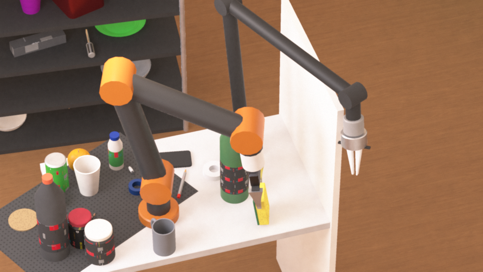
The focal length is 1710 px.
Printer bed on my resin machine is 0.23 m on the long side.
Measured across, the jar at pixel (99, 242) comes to 0.08 m.
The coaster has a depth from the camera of 5.16 m.
